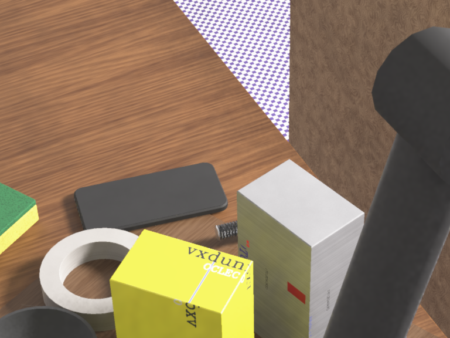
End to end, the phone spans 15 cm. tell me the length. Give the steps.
True span = 15.0 cm (given)
There's nothing to calculate: the length is 15.0 cm.
